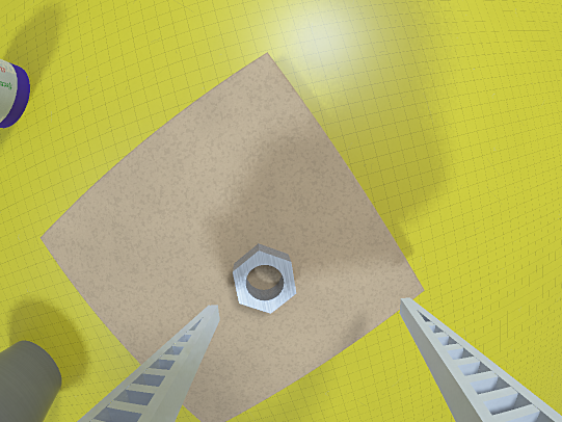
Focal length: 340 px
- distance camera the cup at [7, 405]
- 130 mm.
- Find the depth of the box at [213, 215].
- 153 mm.
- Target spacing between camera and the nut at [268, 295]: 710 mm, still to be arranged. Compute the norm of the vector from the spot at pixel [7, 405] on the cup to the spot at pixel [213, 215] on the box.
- 172 mm.
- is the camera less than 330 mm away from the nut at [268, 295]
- Yes.
